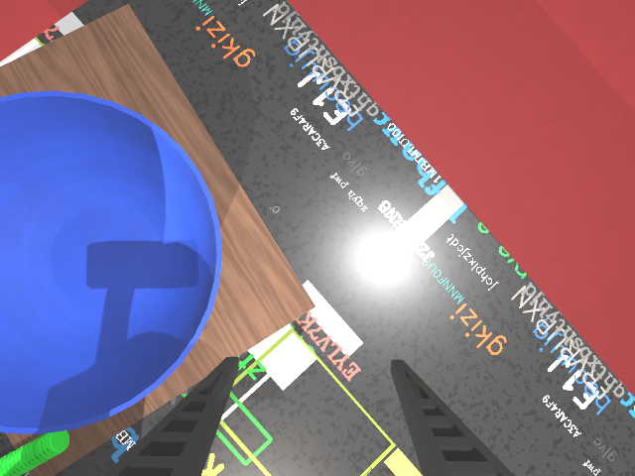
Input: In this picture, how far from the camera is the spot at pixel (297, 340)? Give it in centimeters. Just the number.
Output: 24
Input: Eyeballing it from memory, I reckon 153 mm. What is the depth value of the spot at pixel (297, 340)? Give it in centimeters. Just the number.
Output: 24
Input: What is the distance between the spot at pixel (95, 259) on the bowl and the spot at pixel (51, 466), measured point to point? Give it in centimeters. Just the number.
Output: 14.5
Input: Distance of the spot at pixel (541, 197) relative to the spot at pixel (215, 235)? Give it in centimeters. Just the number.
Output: 126.5
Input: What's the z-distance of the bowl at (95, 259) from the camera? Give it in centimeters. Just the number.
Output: 22.7
